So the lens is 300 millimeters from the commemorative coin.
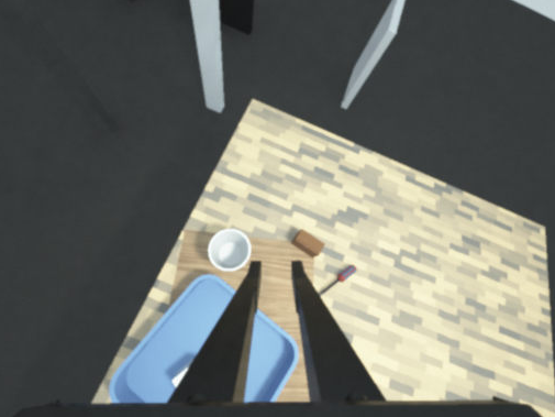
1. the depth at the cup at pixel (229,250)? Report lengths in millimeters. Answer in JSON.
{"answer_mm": 498}
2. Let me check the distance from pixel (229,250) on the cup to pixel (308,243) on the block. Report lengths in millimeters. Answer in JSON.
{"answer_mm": 172}
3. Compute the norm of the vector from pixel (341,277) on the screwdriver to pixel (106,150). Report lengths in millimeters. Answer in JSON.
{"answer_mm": 1607}
